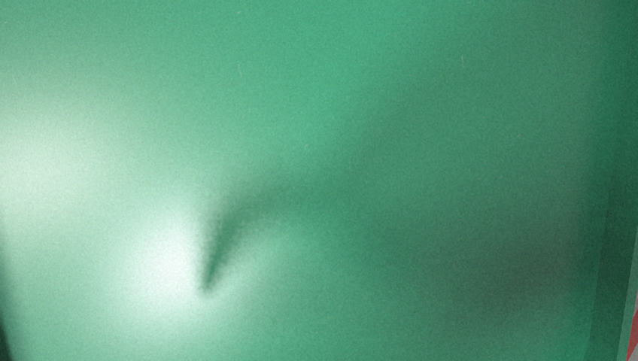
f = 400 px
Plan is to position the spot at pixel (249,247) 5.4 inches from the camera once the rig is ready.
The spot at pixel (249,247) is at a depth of 7.4 inches.
